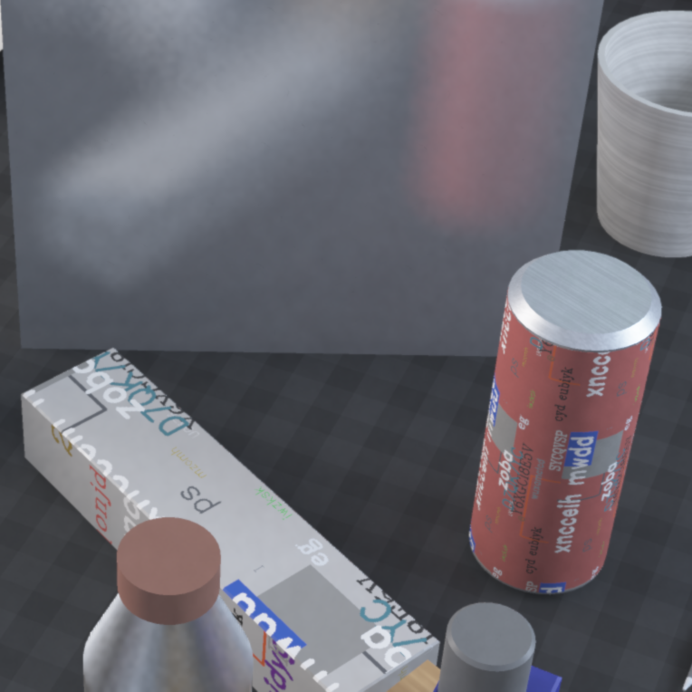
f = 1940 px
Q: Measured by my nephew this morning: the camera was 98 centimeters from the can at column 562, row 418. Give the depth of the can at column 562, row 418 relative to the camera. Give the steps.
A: Distance from the camera = 98.0 cm (your figure)
No estimate is needed, so the answer is 98.0 cm.
